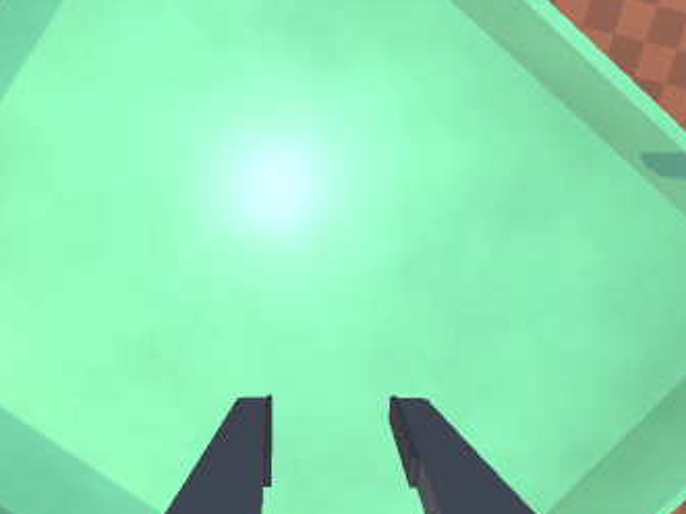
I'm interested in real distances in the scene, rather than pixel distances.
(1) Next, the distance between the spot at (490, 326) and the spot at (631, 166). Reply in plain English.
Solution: As the crow flies, the spot at (490, 326) to the spot at (631, 166) is 0.06 meters.
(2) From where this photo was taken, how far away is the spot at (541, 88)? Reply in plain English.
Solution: The depth of the spot at (541, 88) is 0.19 meters.
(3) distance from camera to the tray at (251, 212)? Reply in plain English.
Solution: The depth of the tray at (251, 212) is 0.18 meters.
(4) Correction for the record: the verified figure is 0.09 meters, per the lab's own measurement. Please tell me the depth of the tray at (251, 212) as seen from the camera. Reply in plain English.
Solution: The tray at (251, 212) has a depth from the camera of 0.09 meters.
